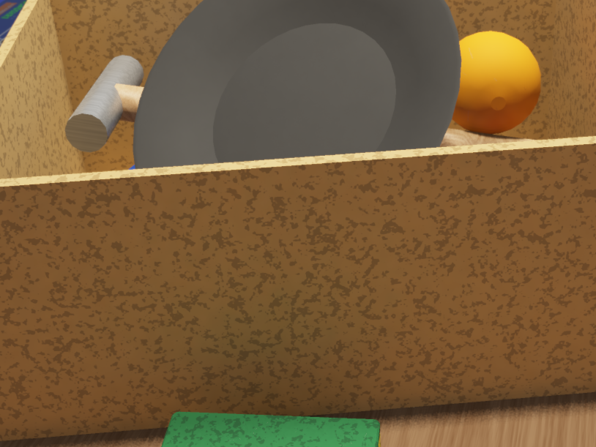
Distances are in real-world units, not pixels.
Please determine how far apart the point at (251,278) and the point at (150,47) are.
30.4 centimeters
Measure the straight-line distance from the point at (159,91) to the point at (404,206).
23.2 centimeters
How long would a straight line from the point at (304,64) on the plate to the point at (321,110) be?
3.9 centimeters
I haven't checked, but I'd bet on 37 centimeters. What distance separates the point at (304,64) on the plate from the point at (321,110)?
3.9 centimeters
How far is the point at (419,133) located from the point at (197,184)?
14.6 centimeters
